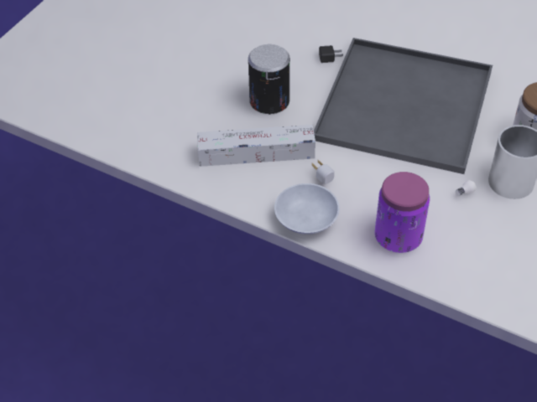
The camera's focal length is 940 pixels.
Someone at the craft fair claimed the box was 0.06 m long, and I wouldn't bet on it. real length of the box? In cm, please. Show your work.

Distance ≈ 159.4 cm
Edges: (198, 149), (315, 141)
Size in the image = √((315 - 198)² + (149 - 141)²) = 117 px
Real size = distance × size in the image / focal length = 159.4 × 117 / 940 = 19.8 cm
